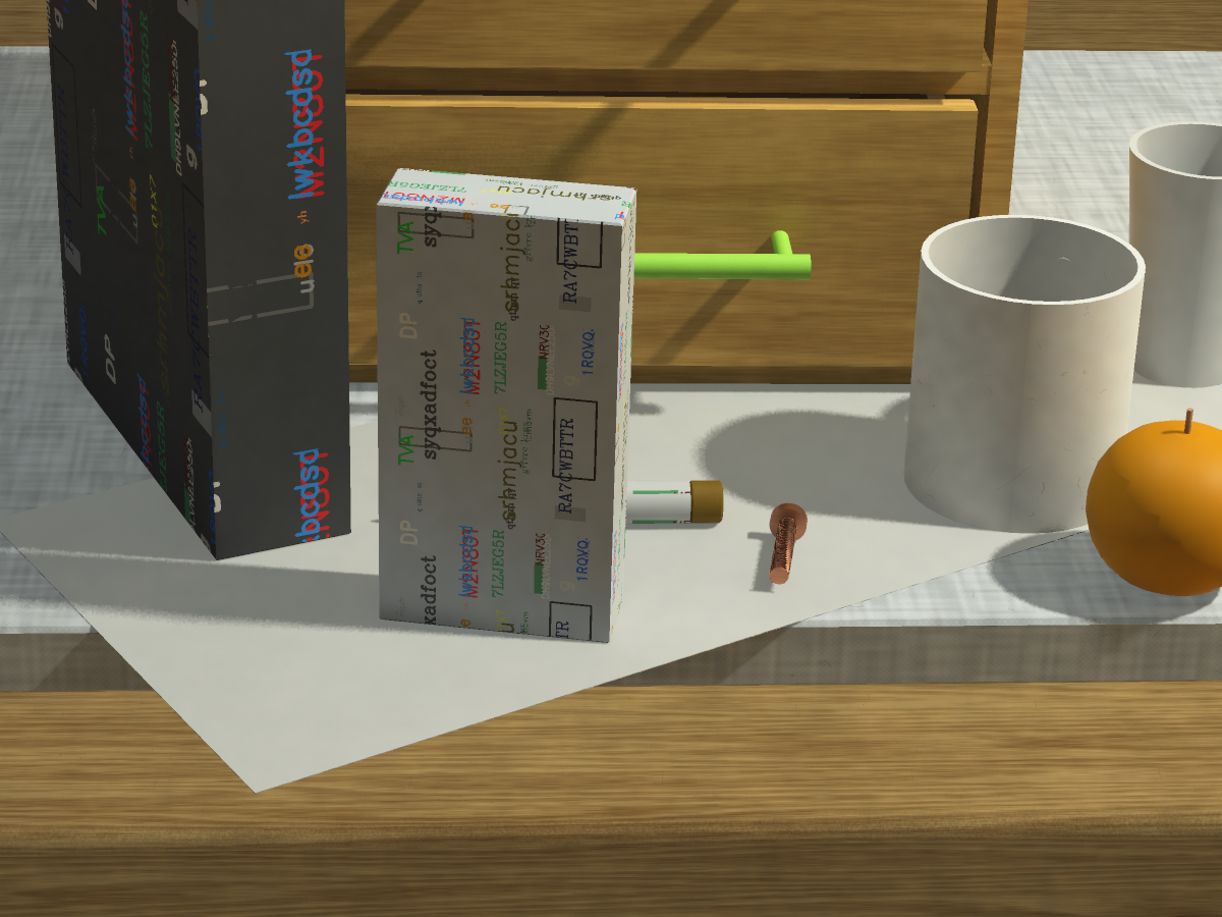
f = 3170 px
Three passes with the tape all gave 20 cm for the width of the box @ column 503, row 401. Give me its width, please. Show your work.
Real span ≈ 20.0 cm (your figure)
There's nothing to calculate: the width is 20.0 cm.
